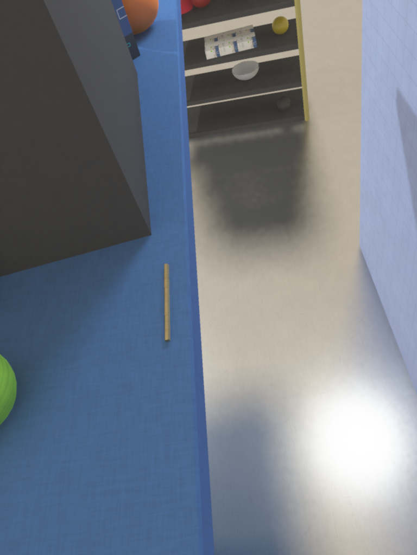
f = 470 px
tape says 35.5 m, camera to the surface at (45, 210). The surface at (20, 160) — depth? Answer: 32.2 cm
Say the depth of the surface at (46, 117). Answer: 30.2 cm
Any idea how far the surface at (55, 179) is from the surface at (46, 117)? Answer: 4.8 cm
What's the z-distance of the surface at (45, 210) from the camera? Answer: That 35.5 m doesn't fit this picture. I'd estimate 35.5 cm.
